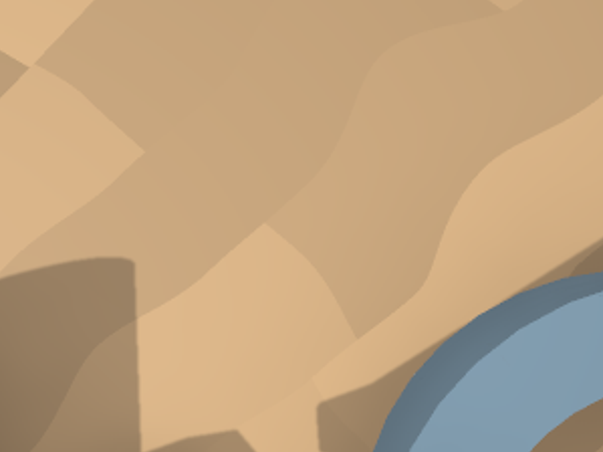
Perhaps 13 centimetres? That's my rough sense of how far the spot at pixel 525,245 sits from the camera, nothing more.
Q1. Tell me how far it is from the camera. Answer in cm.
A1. 15.5 centimetres

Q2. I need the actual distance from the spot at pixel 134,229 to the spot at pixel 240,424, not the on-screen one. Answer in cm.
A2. 4.8 centimetres

